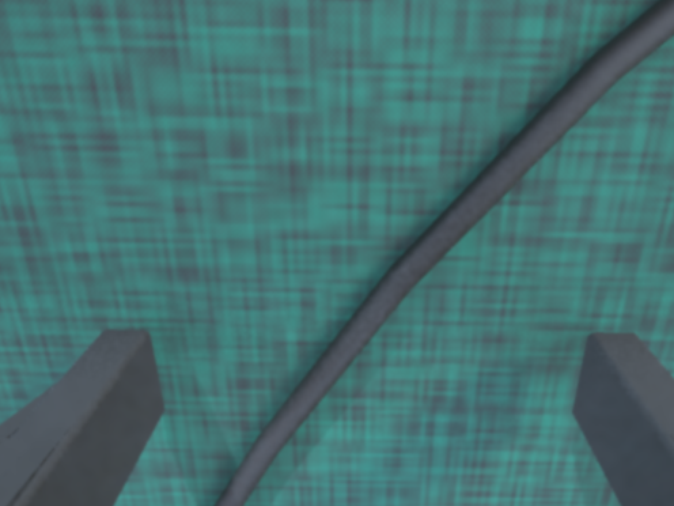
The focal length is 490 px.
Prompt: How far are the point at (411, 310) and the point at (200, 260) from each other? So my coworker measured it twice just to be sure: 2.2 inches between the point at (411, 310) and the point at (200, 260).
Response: 2.2 inches

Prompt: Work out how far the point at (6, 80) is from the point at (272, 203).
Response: 2.5 inches

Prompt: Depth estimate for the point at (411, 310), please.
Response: 5.1 inches

